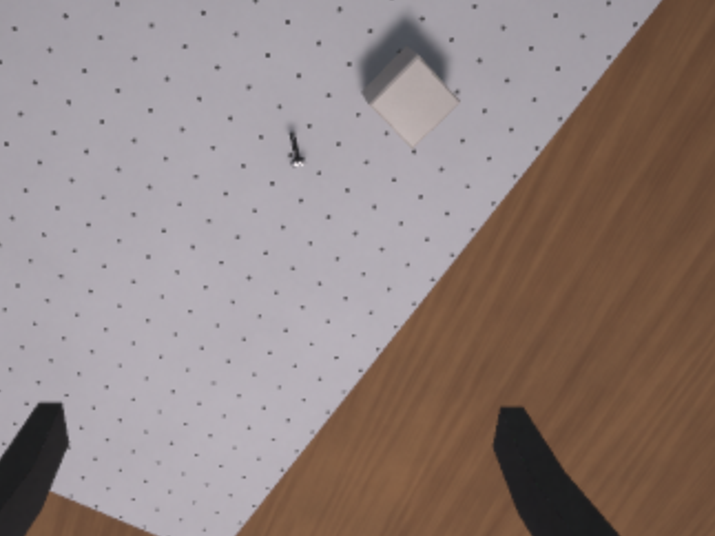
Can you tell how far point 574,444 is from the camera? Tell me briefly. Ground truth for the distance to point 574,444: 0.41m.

0.41m.

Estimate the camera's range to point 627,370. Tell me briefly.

That's 0.392m.

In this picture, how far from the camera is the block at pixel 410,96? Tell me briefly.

Depth: 0.29m.

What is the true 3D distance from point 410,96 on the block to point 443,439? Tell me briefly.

It comes to 0.198m.

